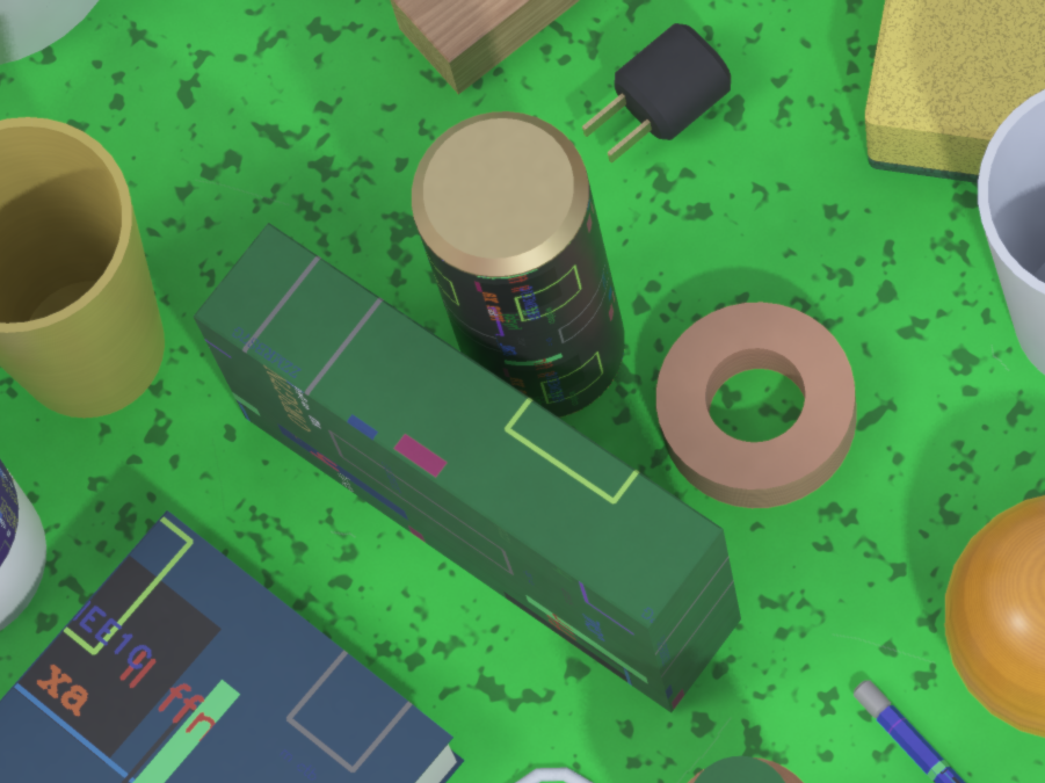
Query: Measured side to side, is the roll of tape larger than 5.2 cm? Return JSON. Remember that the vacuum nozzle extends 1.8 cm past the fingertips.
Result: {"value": true}
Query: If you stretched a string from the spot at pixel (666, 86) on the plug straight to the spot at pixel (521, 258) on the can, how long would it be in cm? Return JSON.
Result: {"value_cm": 15.5}
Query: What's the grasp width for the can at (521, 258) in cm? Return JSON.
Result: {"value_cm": 5.2}
